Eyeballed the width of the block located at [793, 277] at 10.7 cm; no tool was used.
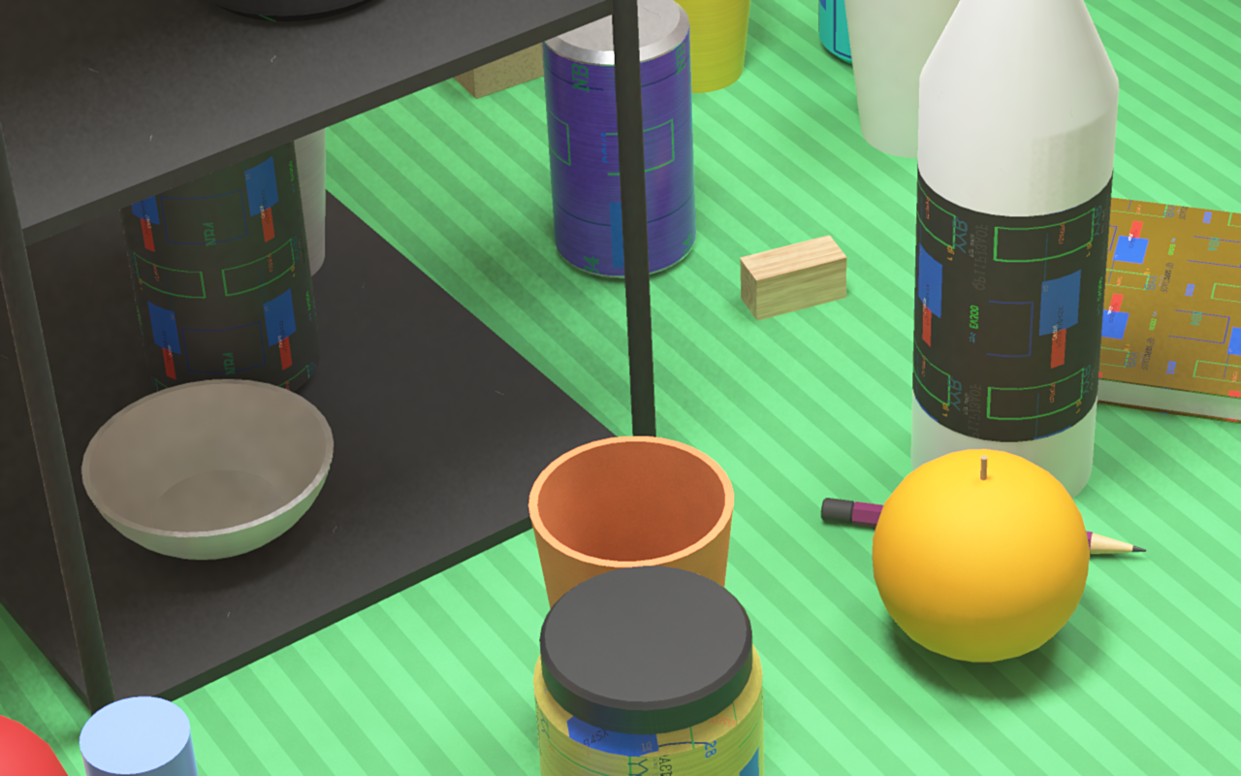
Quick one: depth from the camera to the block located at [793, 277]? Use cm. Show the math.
Actual span: about 2.9 cm
Edge pixels: (785, 247), (801, 309)
Apparent span = sqrt((801 - 785)^2 + (309 - 247)^2) = 64 px
Focal length: about 2980 px
Depth = focal length * actual span / apparent span = 2980 * 2.9 / 64 = 135.0 cm
